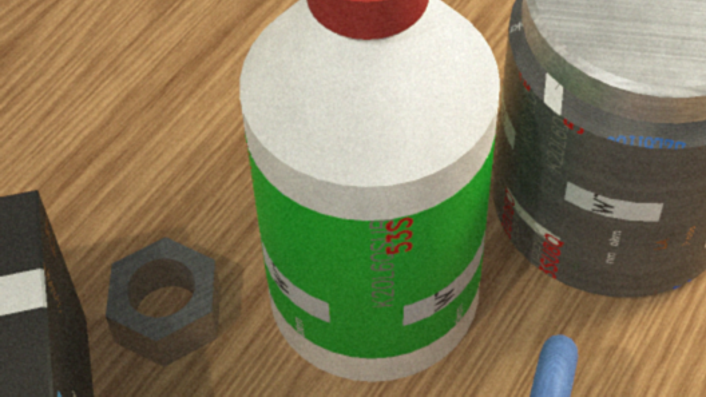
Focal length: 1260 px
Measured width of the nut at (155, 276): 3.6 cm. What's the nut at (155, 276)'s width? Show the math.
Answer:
Real size ≈ 3.6 cm (your figure)
No estimate is needed, so the answer is 3.6 cm.
